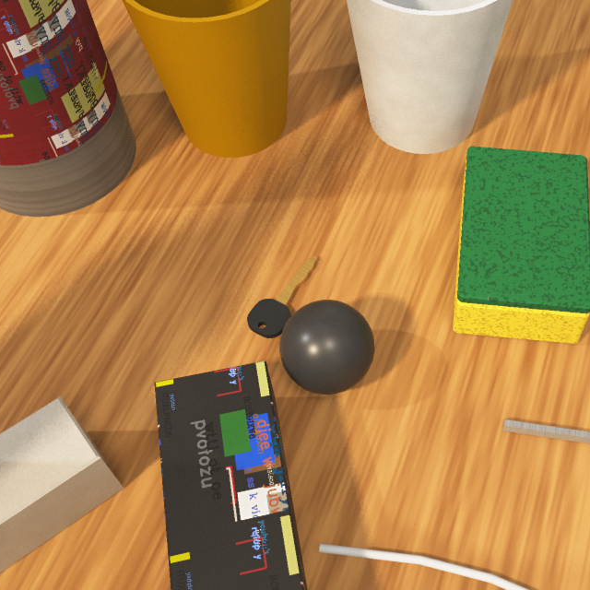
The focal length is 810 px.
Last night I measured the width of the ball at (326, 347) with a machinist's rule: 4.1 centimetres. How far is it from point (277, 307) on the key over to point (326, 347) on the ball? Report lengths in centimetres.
About 6.4 centimetres

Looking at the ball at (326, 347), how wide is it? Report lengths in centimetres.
4.1 centimetres

